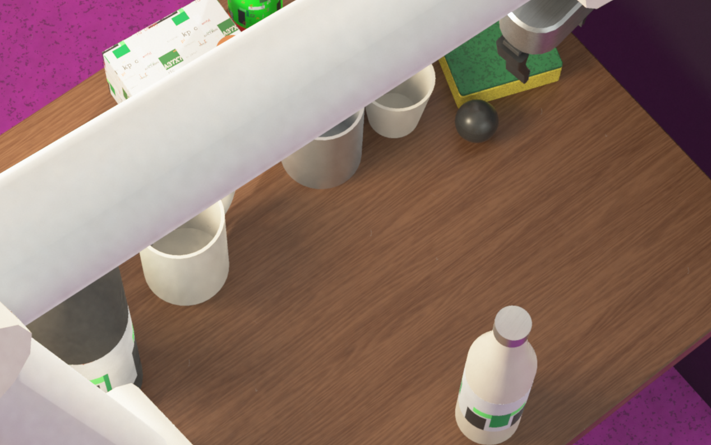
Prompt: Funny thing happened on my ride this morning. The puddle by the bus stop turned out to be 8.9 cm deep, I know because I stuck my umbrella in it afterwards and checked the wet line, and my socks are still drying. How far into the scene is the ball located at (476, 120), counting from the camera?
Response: 180.2 cm

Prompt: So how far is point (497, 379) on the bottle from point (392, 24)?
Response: 47.8 cm

